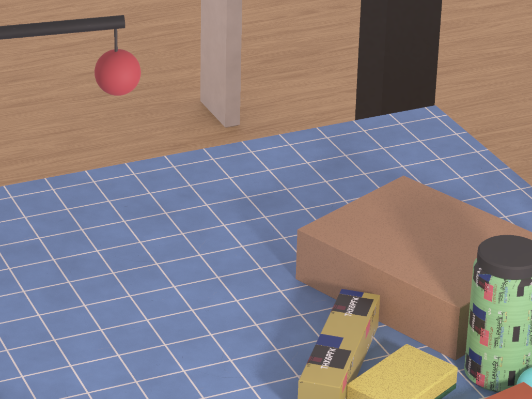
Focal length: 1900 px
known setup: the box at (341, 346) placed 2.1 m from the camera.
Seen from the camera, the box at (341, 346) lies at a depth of 2.1 m.
